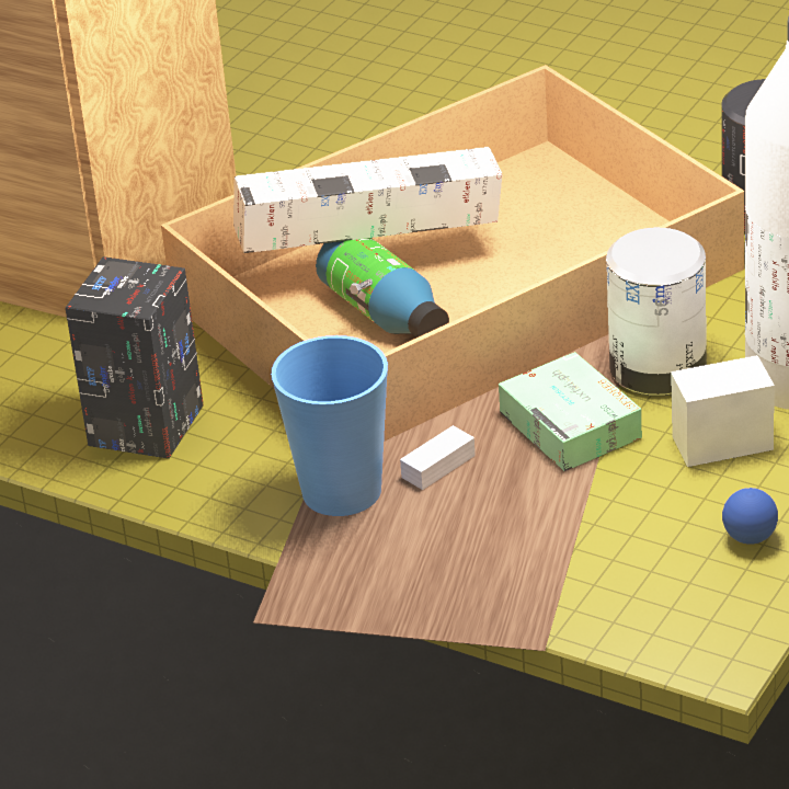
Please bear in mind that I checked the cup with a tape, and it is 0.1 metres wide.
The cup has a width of 0.1 metres.
